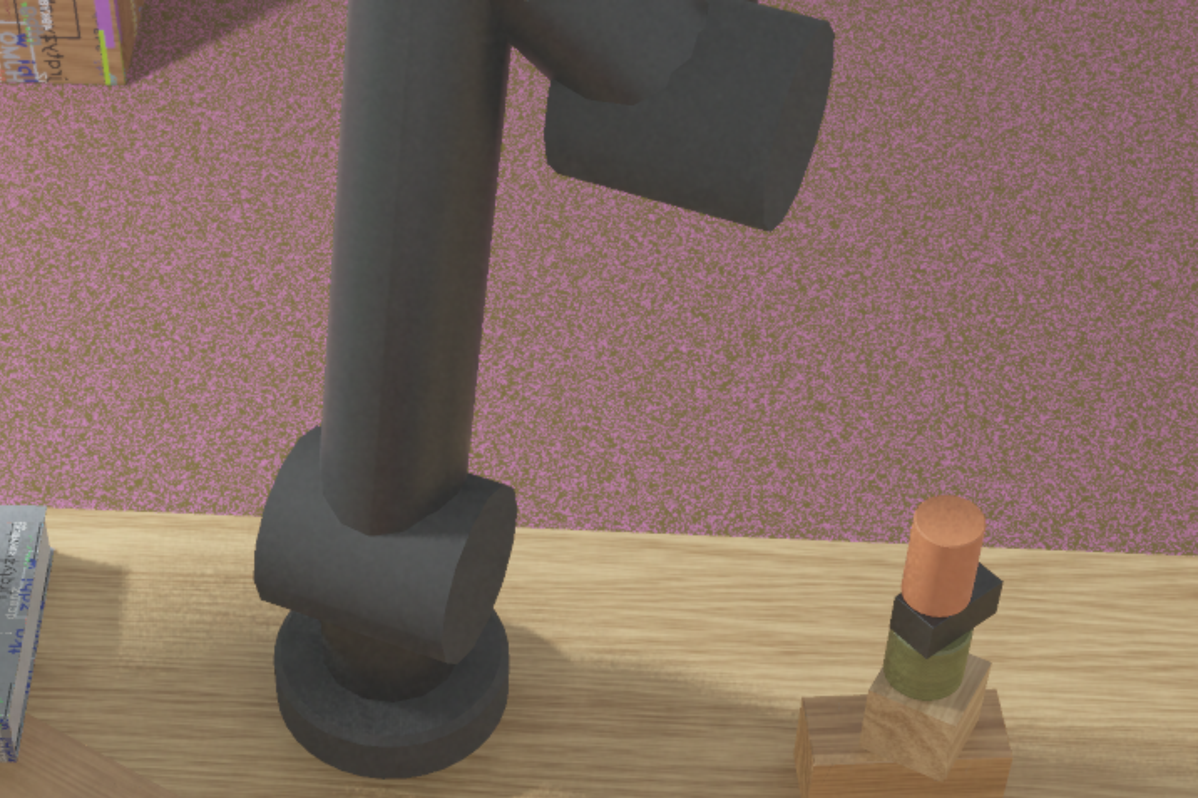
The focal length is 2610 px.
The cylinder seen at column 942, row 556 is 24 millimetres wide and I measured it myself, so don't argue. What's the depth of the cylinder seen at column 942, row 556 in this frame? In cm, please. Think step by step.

Actual size = 2.4 cm (from the question)
Edges: (909, 549), (978, 562)
Size in the image = √((978 − 909)² + (562 − 549)²) = 70 px
Distance from the camera = focal length × actual size ÷ size in the image = 2610 × 2.4 ÷ 70 = 89.5 cm
